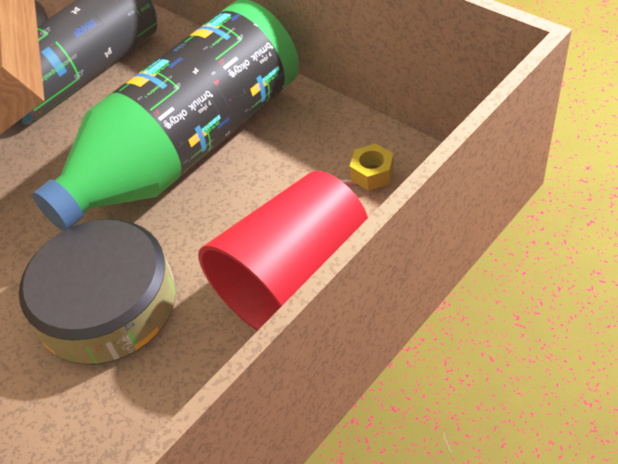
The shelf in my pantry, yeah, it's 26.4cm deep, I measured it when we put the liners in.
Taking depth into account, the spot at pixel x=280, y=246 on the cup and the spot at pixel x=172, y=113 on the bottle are 13cm apart.
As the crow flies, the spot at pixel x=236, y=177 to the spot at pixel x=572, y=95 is 24.2cm.
